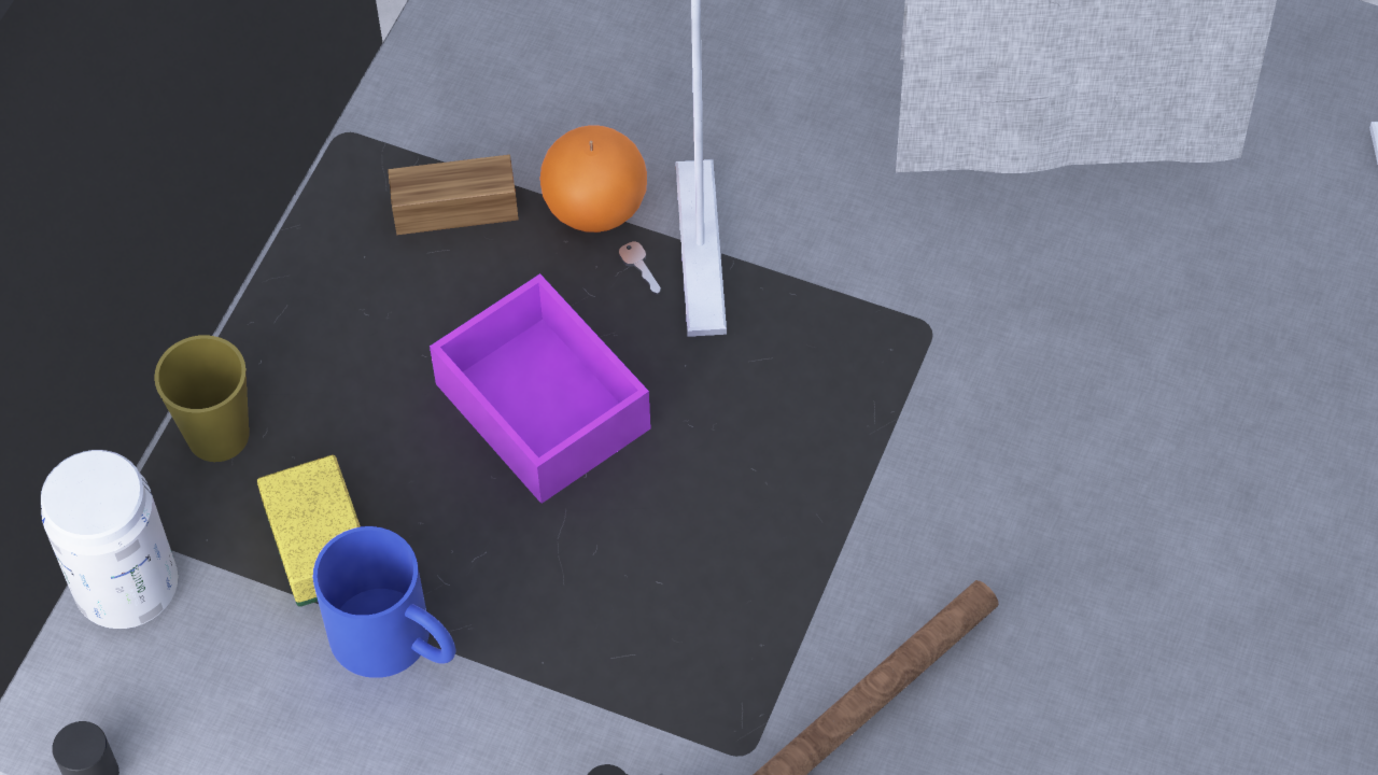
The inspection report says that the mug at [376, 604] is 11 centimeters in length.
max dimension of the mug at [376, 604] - 11 centimeters.
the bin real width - 14 centimeters.
